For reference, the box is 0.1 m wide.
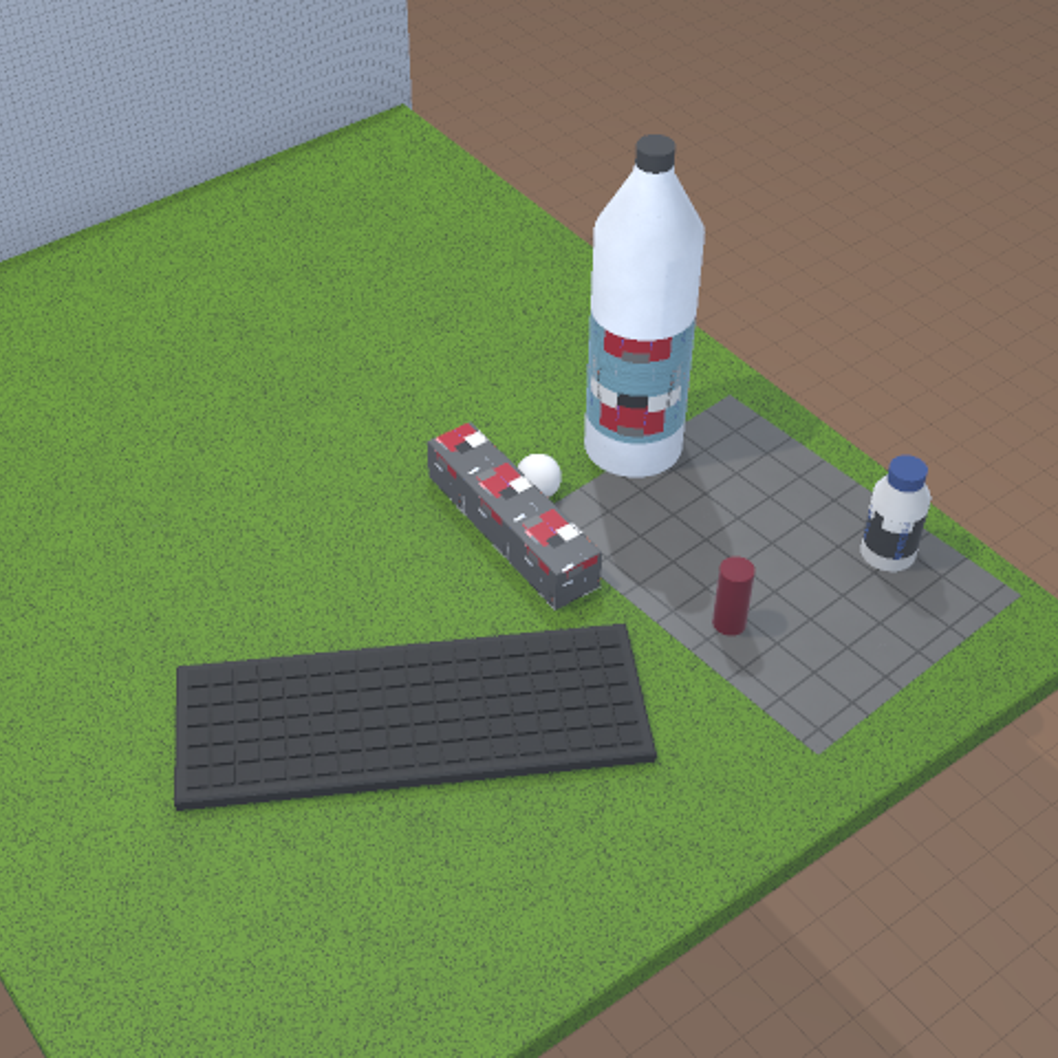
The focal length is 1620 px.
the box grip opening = 0.1 m
